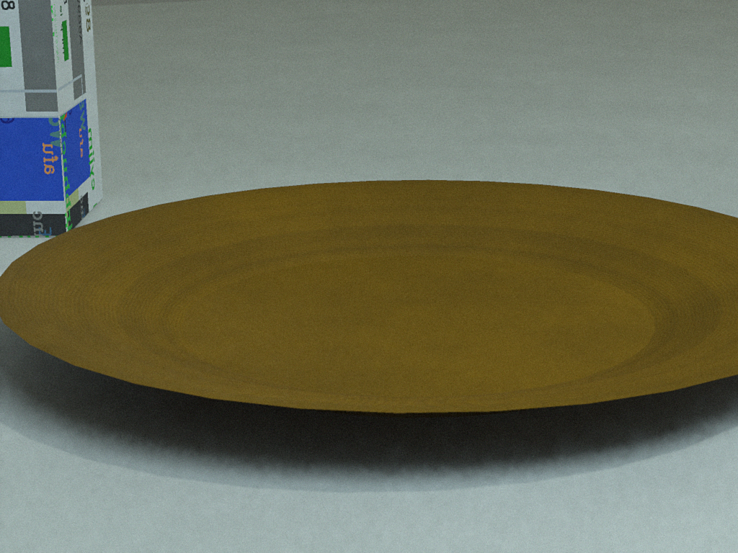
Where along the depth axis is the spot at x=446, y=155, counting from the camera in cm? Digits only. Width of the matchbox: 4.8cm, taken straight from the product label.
64.5
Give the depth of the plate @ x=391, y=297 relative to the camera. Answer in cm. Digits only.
42.1
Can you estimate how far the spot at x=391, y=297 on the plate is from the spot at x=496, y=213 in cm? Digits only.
7.6
